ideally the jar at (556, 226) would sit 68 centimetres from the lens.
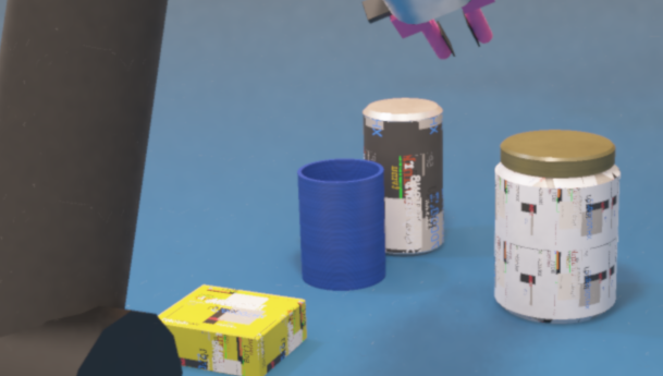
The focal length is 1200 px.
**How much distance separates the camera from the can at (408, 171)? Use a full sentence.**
Along the camera's viewing axis, the can at (408, 171) is 97.1 centimetres out.

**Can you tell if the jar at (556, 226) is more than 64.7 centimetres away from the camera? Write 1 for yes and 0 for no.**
1

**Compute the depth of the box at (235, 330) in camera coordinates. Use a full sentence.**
The box at (235, 330) sits 79 centimetres from the camera.

